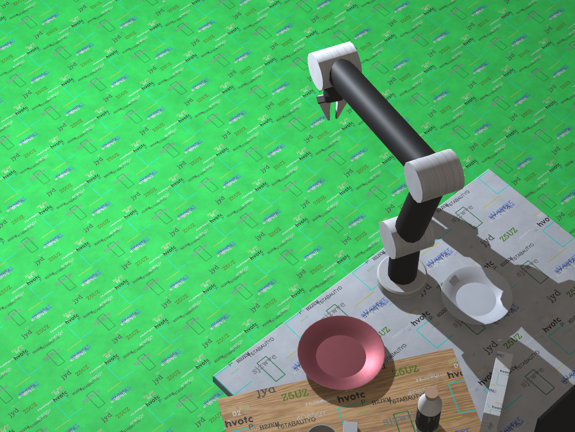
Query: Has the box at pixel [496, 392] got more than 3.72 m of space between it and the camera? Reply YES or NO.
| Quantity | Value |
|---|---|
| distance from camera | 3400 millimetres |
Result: NO.
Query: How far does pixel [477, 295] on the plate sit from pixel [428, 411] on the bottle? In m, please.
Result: 0.38 m.
